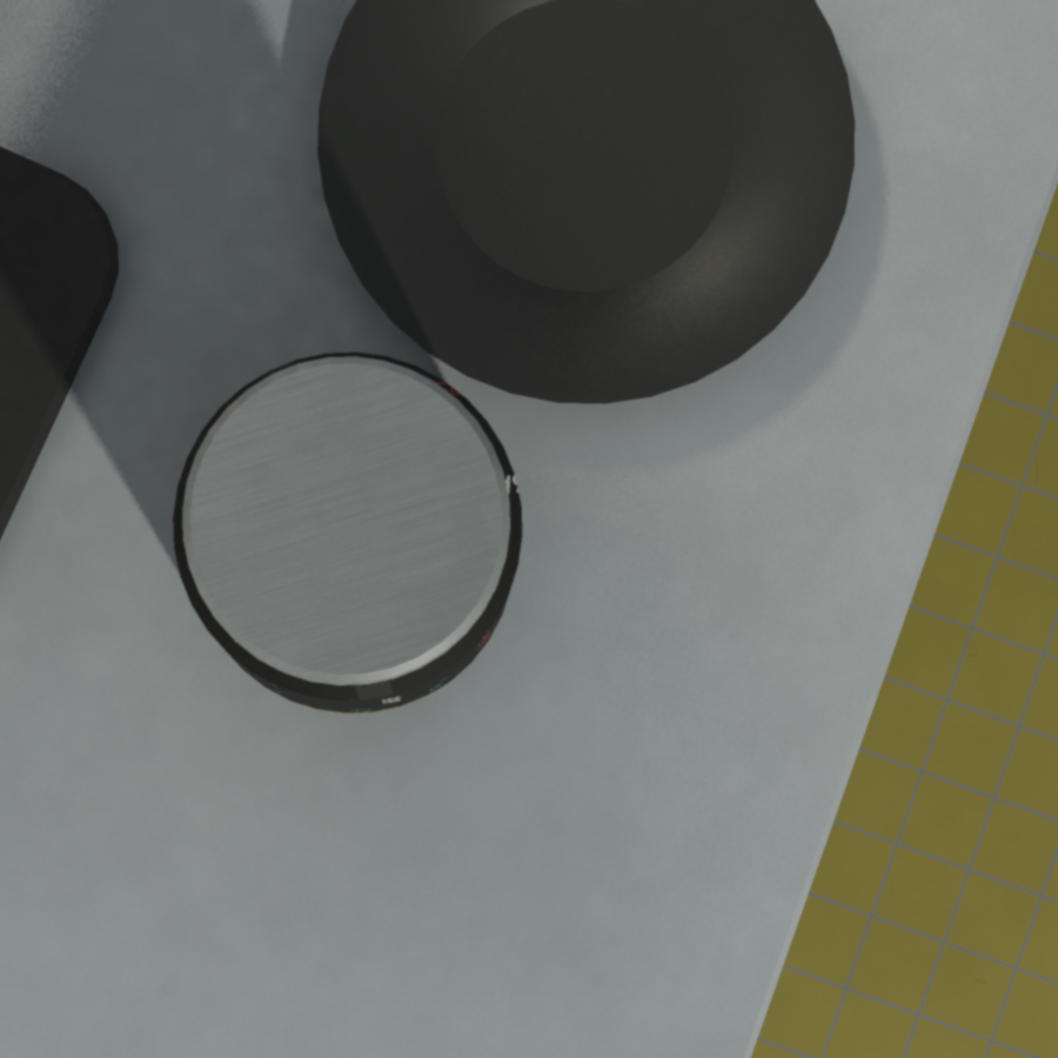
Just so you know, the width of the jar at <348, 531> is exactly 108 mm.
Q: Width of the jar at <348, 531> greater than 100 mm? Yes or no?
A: Yes.
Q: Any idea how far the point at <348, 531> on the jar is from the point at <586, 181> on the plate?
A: About 203 mm.
